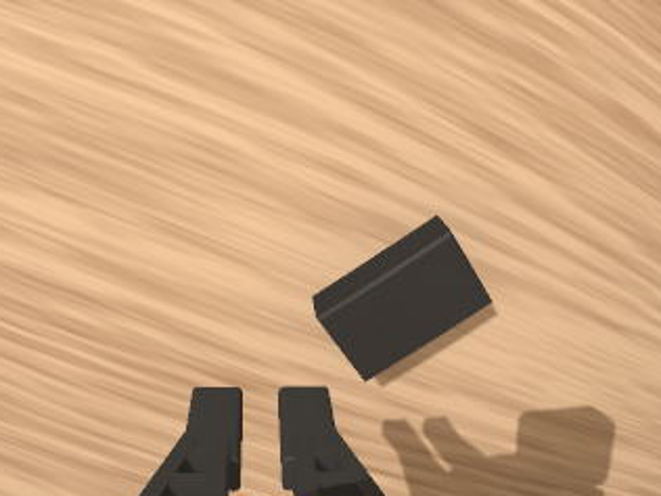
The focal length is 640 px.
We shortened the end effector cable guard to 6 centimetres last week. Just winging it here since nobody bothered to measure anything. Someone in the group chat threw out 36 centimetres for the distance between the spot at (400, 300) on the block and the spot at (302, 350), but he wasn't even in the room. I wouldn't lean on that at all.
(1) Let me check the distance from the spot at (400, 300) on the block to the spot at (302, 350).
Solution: roughly 5 centimetres
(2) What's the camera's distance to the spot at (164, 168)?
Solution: roughly 21.9 centimetres
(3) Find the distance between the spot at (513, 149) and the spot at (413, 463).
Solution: roughly 14.5 centimetres
